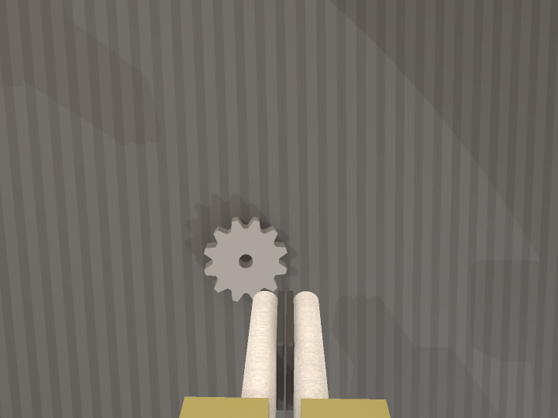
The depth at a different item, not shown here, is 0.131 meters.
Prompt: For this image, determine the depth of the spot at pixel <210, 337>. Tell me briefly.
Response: About 0.229 meters from the camera.

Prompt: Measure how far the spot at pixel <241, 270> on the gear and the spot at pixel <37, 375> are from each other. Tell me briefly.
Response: Approximately 0.114 meters.

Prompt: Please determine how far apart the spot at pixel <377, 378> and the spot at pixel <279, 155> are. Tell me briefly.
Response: Around 0.126 meters.

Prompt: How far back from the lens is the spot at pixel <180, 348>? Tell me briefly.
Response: Roughly 0.229 meters.

